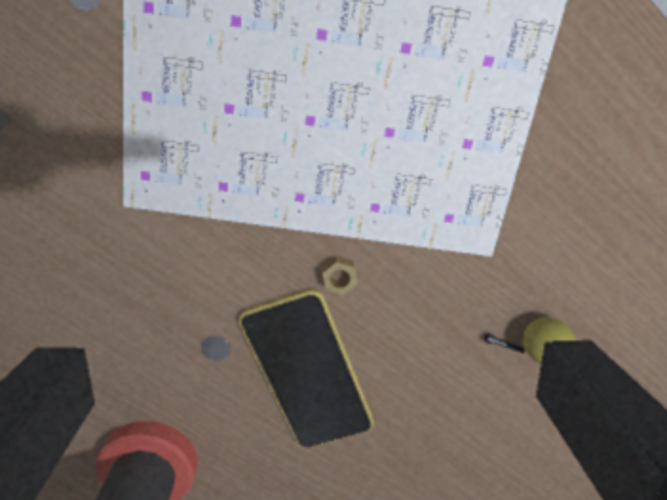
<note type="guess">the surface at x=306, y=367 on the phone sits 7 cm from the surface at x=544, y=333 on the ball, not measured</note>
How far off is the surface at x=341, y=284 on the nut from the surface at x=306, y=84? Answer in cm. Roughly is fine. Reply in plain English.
Measured point to point, the surface at x=341, y=284 on the nut and the surface at x=306, y=84 are 16 cm apart.
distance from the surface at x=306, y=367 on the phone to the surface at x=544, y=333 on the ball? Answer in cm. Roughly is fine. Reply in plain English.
Going straight from the surface at x=306, y=367 on the phone to the surface at x=544, y=333 on the ball covers 20 cm.
